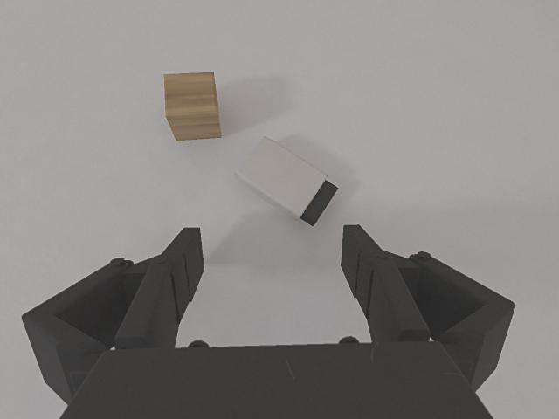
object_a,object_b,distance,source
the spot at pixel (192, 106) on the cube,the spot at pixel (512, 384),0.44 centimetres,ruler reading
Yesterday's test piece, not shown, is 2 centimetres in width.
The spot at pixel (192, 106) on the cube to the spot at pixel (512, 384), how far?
I think there's been a mix-up: it looks like 22 centimetres, not 0.44 centimetres.

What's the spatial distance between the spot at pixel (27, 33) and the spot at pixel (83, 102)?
I'd say 6 centimetres.

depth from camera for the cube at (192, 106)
The camera is 15 centimetres from the cube at (192, 106).

